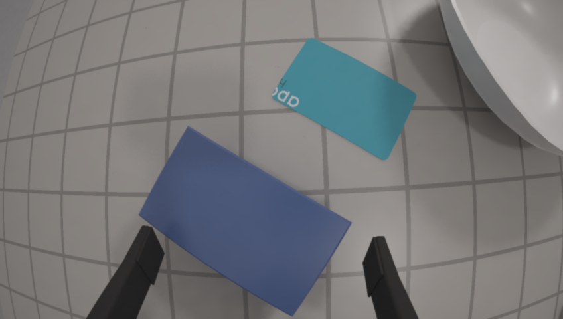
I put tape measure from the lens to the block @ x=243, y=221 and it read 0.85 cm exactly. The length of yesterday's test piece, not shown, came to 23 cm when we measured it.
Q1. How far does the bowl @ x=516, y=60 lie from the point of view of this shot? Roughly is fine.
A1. around 17 cm

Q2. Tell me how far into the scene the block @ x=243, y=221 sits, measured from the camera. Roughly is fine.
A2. It looks closer to 12 cm, so I'd double-check that 0.85 cm.

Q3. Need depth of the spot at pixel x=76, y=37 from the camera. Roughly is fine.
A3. around 21 cm

